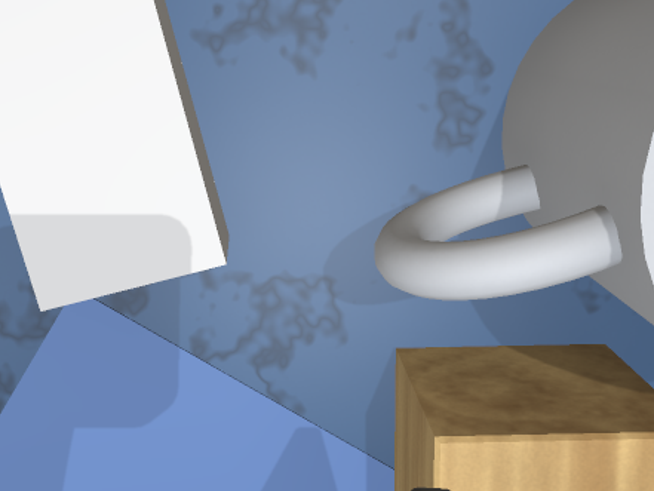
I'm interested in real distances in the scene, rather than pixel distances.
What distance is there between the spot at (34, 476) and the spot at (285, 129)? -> approx. 4.1 in
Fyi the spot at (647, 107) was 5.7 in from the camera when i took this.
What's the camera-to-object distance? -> 5.7 in
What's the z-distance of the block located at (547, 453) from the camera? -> approx. 7.2 in
